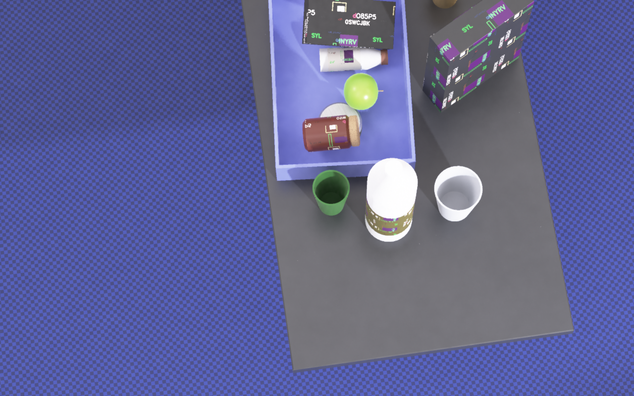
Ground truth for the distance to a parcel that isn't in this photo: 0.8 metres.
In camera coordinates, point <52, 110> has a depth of 3.9 metres.
